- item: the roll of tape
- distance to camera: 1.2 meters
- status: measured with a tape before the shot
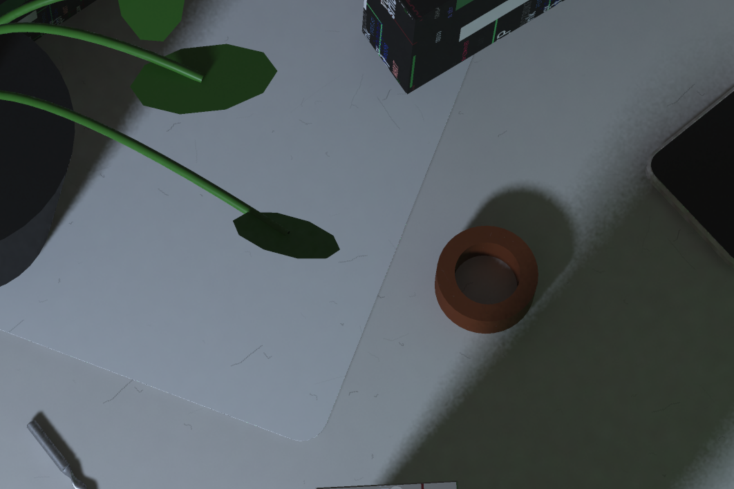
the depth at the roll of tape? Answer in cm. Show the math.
Distance from the camera = 120.0 cm, as given
No estimate is needed, so the answer is 120.0 cm.
